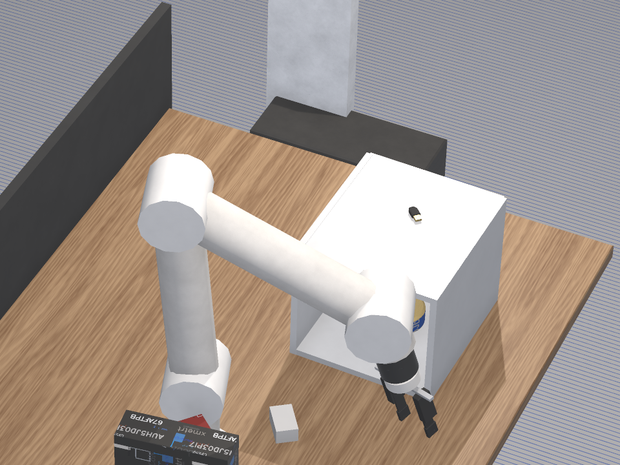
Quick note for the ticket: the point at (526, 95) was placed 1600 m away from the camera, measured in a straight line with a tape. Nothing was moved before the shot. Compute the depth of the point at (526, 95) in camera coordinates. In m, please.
1600 m can't be right. It looks like about 7.2 m.
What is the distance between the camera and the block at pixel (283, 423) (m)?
4.97 m
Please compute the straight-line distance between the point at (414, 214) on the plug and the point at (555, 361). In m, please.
1.52 m
